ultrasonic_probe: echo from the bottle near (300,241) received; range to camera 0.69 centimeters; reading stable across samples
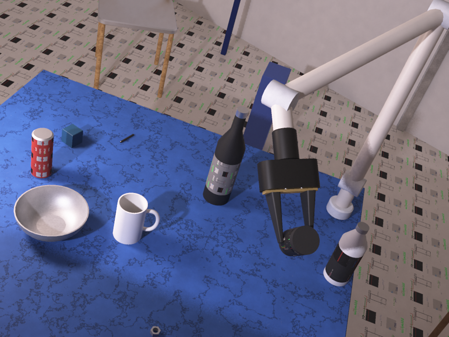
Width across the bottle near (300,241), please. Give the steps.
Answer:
0.69 centimeters can't be right, so I'll go by the picture.
Depth ≈ 107.8 cm
Opposite edges: (296, 227), (301, 255)
Span in the image = √((301 − 296)² + (255 − 227)²) = 28 px
Focal length ≈ 570 px
True span = depth × span in the image / focal length = 107.8 × 28 / 570 = 5.3 cm
